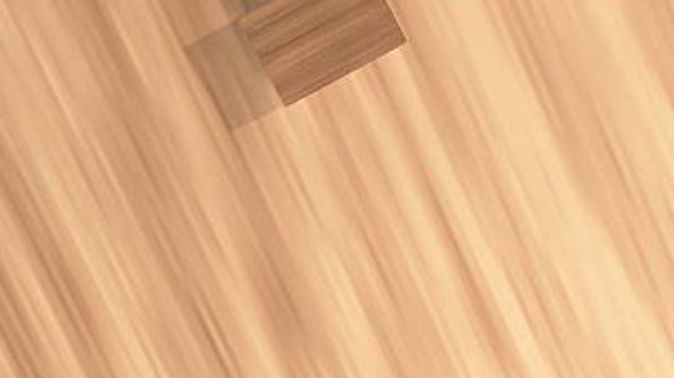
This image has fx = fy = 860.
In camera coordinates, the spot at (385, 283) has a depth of 234 millimetres.
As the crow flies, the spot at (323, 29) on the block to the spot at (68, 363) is 116 millimetres.
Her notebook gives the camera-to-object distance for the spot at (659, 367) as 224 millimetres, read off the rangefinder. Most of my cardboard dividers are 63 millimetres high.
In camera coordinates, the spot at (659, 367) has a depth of 224 millimetres.
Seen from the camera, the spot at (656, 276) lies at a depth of 220 millimetres.
